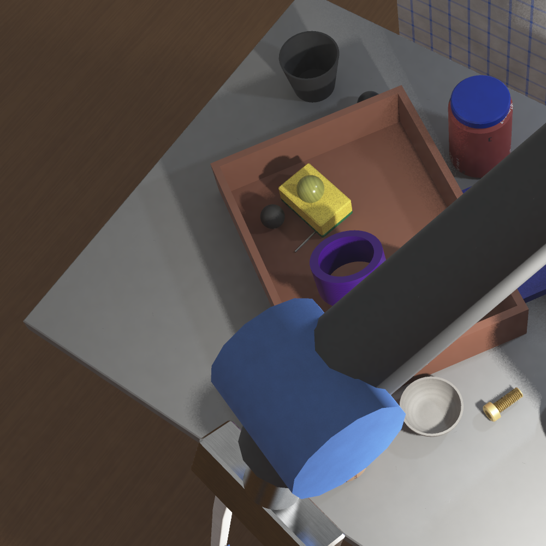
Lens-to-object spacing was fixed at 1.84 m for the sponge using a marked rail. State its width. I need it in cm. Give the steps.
Distance from the camera ≈ 184.0 cm (from the question)
Edge pixels: (300, 217), (331, 183)
Size in pixels = √((331 - 300)² + (217 - 183)²) = 46 px
Focal length ≈ 1290 px
Actual size = distance from the camera · size in pixels / focal length = 184.0 · 46 / 1290 = 6.6 cm
